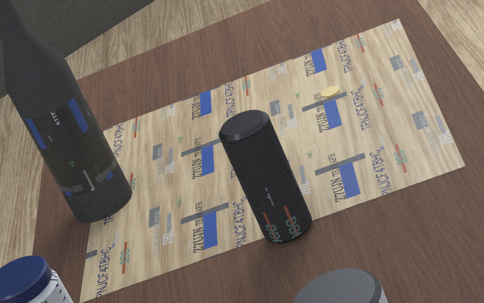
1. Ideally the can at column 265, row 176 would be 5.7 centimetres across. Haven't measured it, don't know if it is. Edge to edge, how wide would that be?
Around 5.2 centimetres across.
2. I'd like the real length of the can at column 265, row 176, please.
14 centimetres, roughly.
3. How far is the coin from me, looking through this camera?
It's roughly 141.6 centimetres from the lens.
